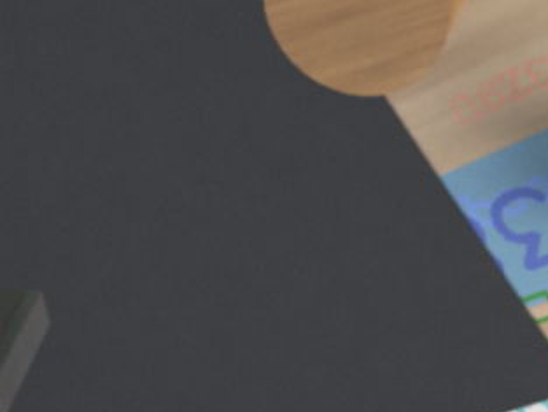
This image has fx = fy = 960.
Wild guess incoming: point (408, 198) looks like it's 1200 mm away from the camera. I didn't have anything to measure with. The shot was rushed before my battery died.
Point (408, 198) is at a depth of 1273 mm.
